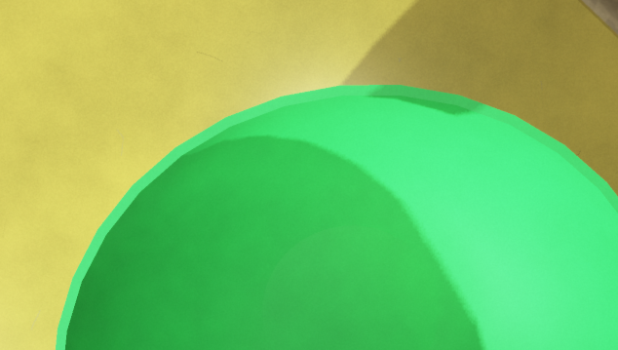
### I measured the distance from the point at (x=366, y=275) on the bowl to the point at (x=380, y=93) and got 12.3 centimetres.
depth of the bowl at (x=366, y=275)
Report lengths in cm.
27.1

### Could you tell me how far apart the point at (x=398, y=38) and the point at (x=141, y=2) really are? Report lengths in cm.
12.3

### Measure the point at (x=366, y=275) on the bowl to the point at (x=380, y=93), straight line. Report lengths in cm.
12.3

